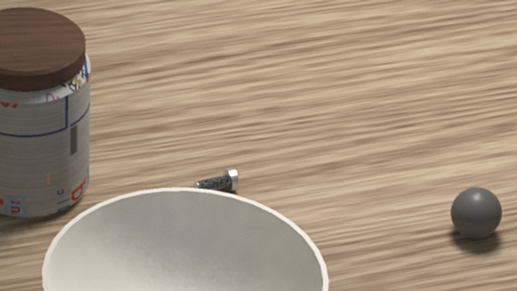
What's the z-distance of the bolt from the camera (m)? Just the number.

1.32

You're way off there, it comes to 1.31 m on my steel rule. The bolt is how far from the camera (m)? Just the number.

1.31

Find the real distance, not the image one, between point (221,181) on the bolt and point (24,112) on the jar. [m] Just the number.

0.15

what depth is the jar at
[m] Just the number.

1.23

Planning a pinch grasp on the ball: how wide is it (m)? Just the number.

0.03

